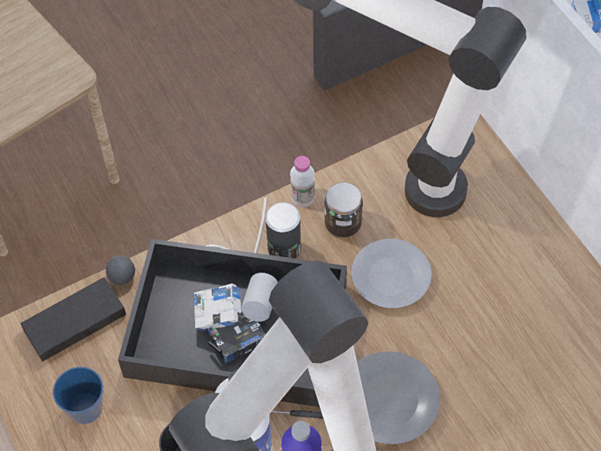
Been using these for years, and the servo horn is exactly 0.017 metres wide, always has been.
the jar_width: 0.07 metres
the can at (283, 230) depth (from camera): 2.26 metres
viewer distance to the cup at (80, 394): 2.22 metres
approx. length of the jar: 0.11 metres
